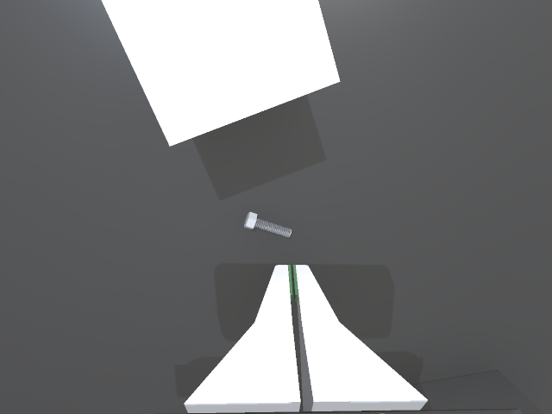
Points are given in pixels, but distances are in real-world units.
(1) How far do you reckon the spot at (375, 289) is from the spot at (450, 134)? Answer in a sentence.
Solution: A string stretched from the spot at (375, 289) to the spot at (450, 134) would measure 7.7cm.
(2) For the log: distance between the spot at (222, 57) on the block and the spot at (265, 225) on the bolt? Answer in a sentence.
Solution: Going straight from the spot at (222, 57) on the block to the spot at (265, 225) on the bolt covers 7.1cm.
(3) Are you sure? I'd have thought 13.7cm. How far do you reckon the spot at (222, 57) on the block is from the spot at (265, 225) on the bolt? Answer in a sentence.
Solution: Between the spot at (222, 57) on the block and the spot at (265, 225) on the bolt, the distance is 7.1cm.
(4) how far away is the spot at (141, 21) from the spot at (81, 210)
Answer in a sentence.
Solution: A string stretched from the spot at (81, 210) to the spot at (141, 21) would measure 8.4cm.
